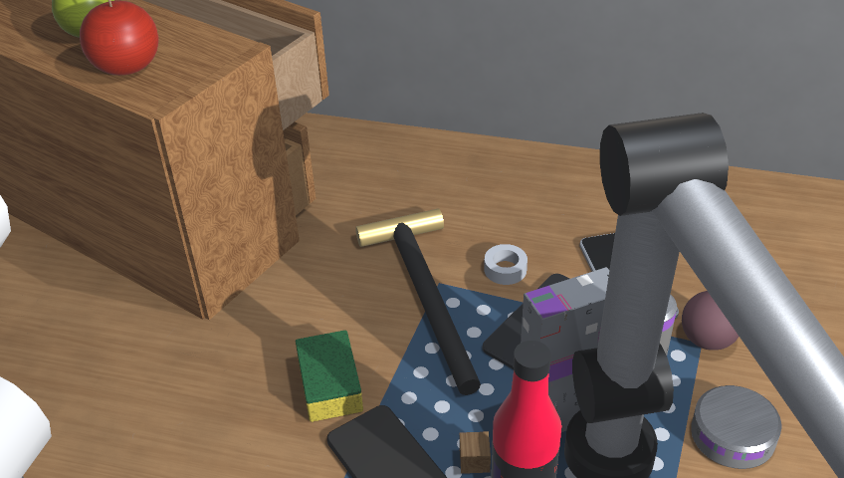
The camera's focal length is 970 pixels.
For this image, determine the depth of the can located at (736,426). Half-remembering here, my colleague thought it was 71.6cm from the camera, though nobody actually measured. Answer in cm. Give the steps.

True size ≈ 8.3 cm
Endpoints: (693, 413), (777, 441)
Size in the image = sqrt((777 - 693)^2 + (441 - 413)^2) = 89 px
Depth = focal length * true size / size in the image = 970 * 8.3 / 89 = 90.5 cm
